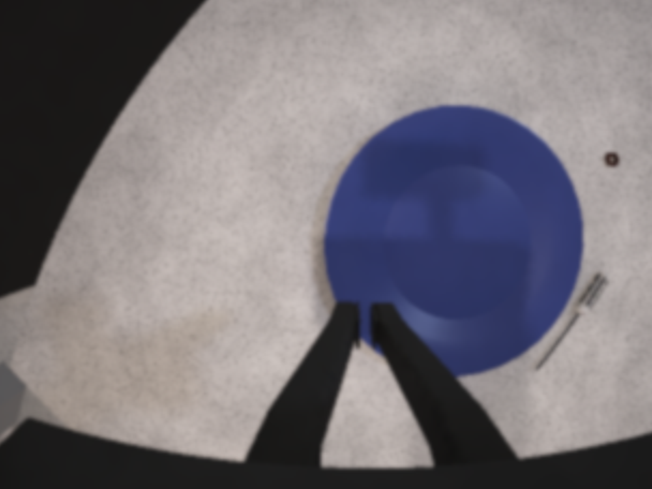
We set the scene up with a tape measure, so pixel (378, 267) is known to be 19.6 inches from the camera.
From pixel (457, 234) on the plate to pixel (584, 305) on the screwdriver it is 9.2 inches.
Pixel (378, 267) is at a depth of 19.6 inches.
